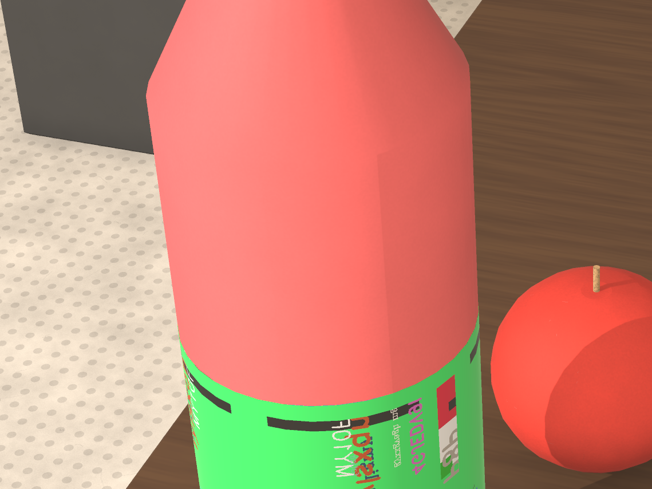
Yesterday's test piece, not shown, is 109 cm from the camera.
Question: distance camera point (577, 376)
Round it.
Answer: Estimated at 72 cm.

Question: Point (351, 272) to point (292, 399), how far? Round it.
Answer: 5 cm or so.

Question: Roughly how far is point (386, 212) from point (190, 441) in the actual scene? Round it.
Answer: Around 29 cm.

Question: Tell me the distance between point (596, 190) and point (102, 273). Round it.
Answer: approx 118 cm

